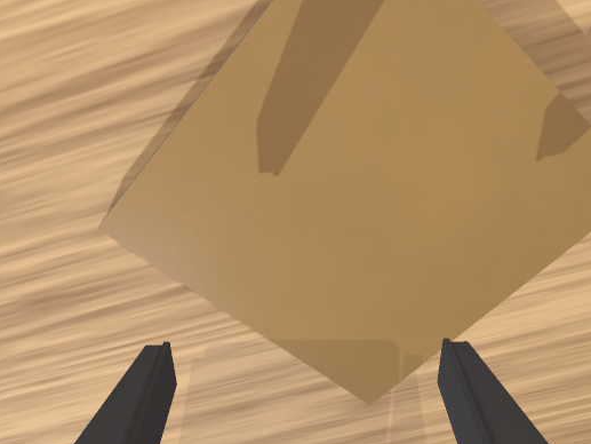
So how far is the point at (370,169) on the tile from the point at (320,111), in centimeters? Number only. 2
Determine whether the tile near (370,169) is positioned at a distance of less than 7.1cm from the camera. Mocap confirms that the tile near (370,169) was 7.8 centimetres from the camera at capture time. No.
